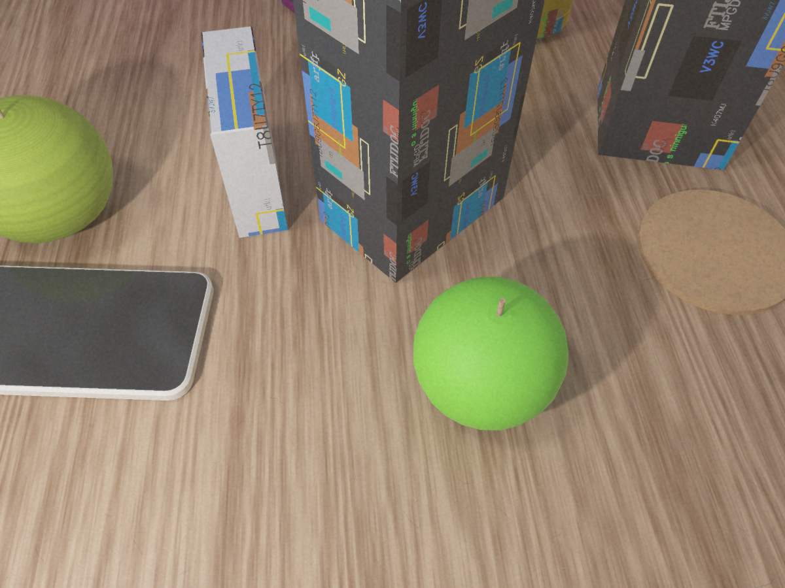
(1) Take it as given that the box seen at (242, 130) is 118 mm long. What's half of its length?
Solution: 59 mm
